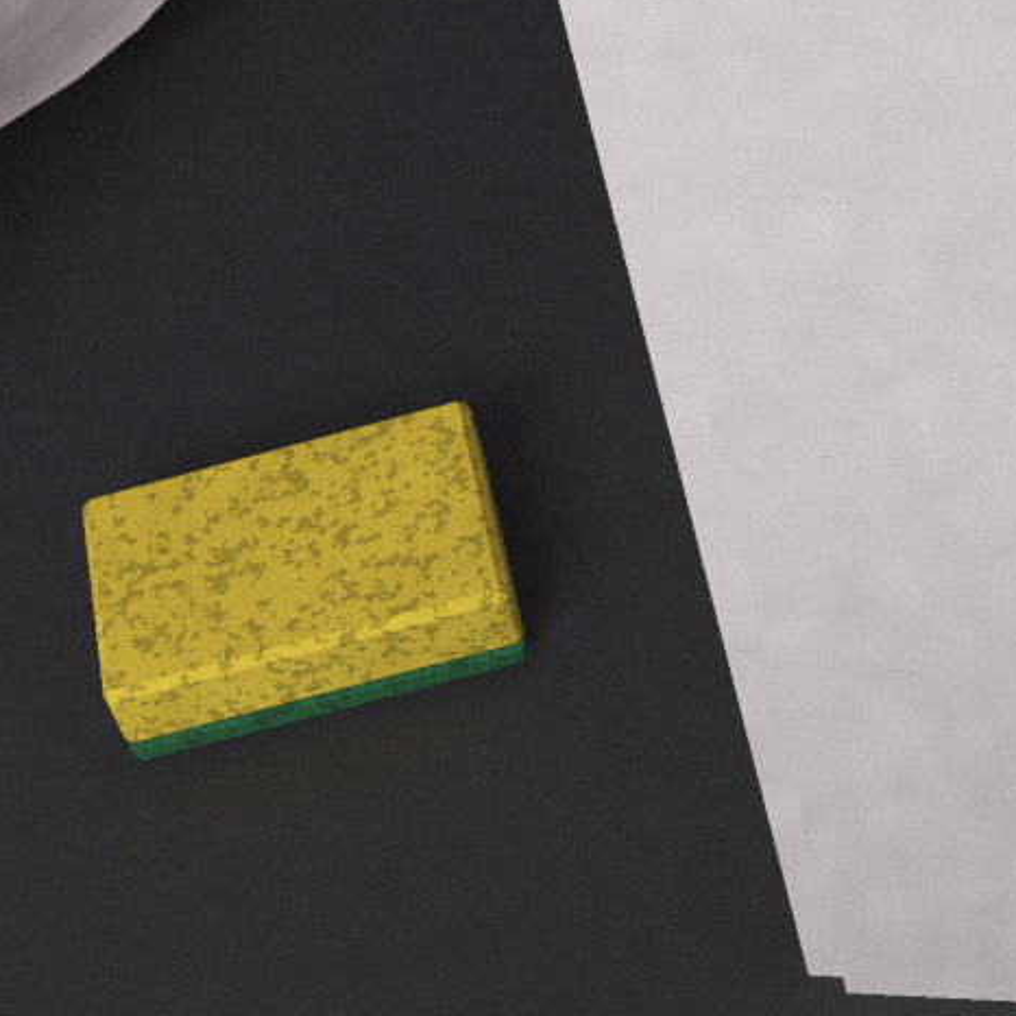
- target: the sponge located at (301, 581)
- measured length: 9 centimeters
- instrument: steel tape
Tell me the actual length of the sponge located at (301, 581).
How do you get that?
True size = 9.0 cm (from the question)
No estimate is needed, so the answer is 9.0 cm.
